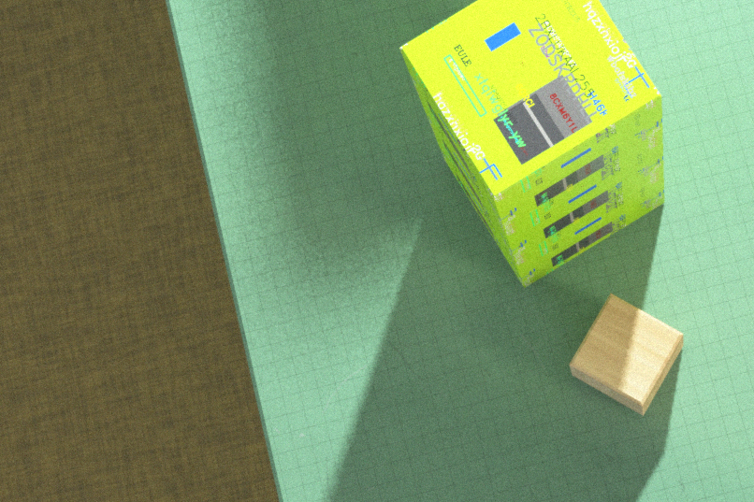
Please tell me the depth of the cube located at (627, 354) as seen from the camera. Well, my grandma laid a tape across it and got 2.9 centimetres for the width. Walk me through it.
True span ≈ 2.9 cm (your figure)
Edge pixels: (587, 331), (665, 376)
Apparent span = sqrt((665 - 587)^2 + (376 - 331)^2) = 90 px
Focal length ≈ 2550 px
Depth = focal length * true span / apparent span = 2550 * 2.9 / 90 = 82.2 cm
